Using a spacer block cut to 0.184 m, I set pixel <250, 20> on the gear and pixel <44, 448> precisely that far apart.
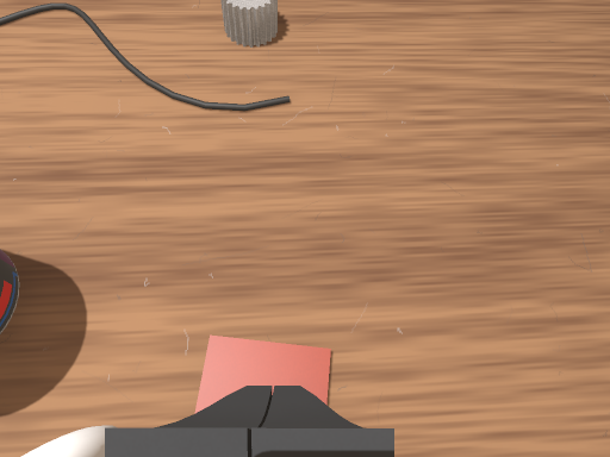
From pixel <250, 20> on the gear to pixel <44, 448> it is 0.184 m.
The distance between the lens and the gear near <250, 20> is 0.203 m.
